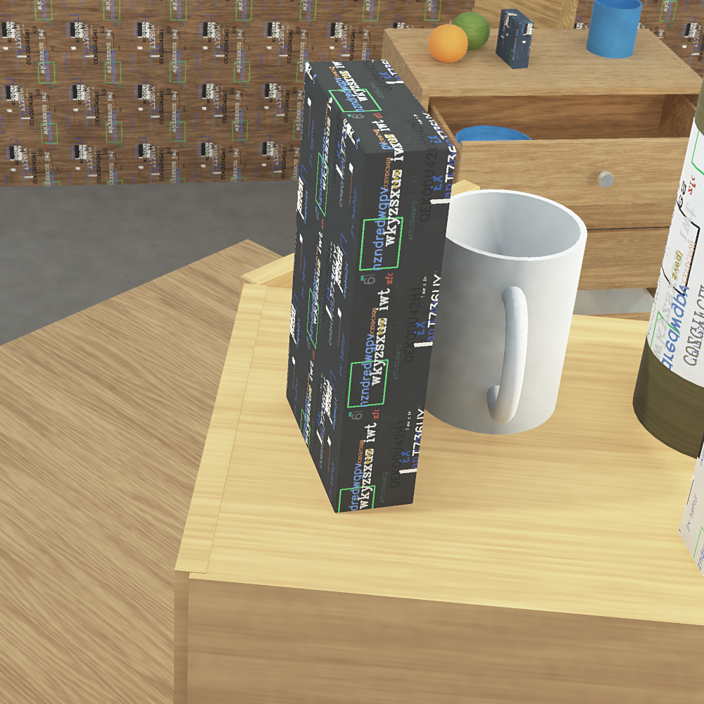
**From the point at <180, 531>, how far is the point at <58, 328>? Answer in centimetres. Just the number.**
38.2

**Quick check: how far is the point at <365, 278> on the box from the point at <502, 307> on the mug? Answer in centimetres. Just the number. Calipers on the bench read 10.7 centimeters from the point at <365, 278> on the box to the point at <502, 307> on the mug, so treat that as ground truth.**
10.7

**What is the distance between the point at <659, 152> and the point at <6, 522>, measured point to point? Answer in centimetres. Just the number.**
140.4

